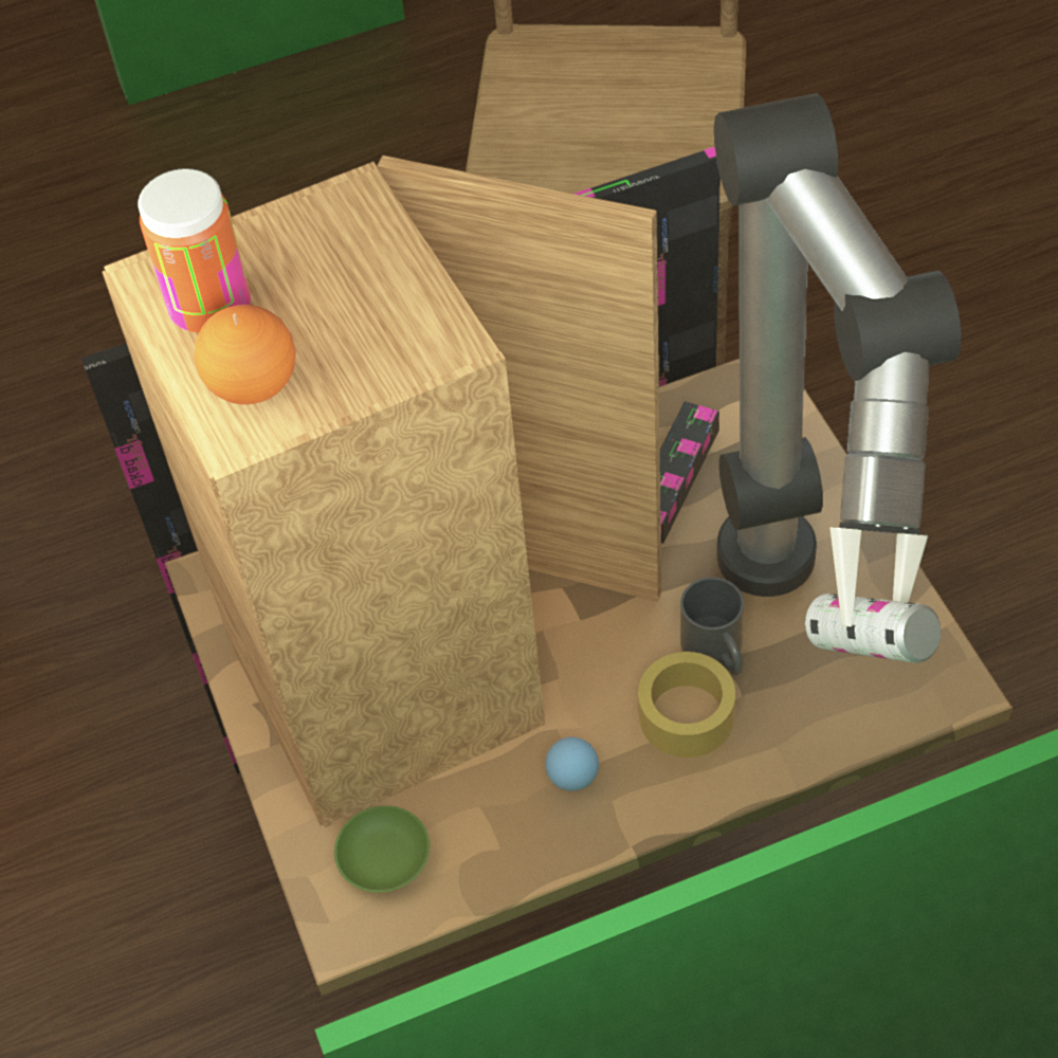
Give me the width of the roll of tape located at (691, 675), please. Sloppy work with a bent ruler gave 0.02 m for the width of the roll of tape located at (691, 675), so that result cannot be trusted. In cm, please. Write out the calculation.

Distance from the camera ~ 207.1 cm
Opposite edges: (638, 704), (734, 704)
Span in pixels = 734 - 638 = 96 px
Focal length ~ 1950 px
Real span = distance from the camera * span in pixels / focal length = 207.1 * 96 / 1950 = 10.2 cm
